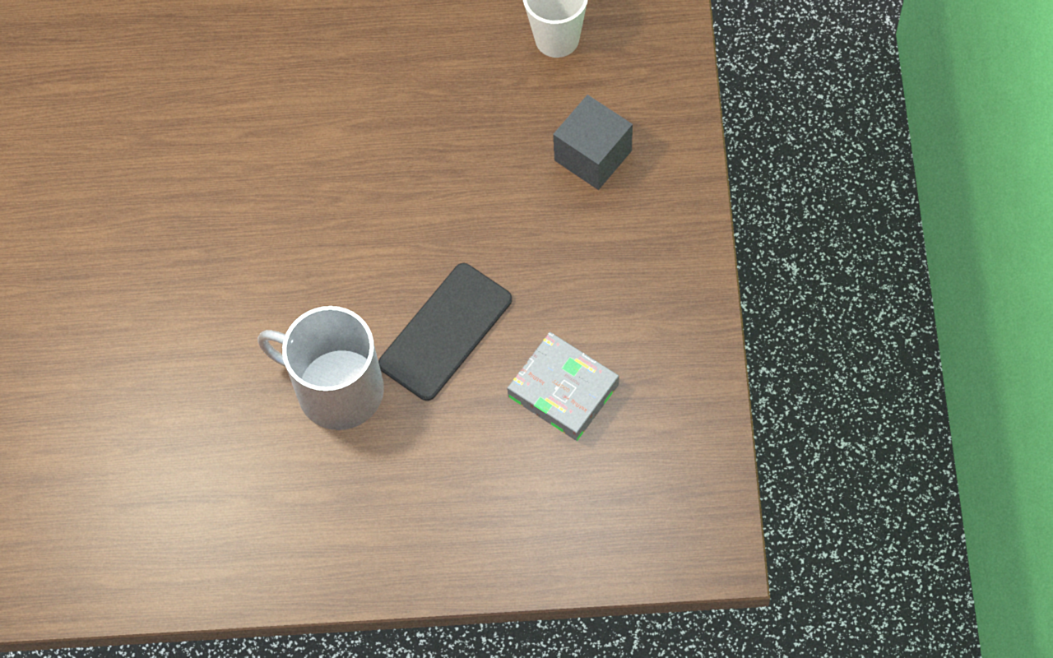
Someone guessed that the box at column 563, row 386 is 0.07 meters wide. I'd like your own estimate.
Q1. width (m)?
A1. Looks like 0.09 meters.

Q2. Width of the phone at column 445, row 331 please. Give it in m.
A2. Just about 0.07 meters.

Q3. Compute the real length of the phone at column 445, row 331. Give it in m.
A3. Somewhere around 0.14 meters.

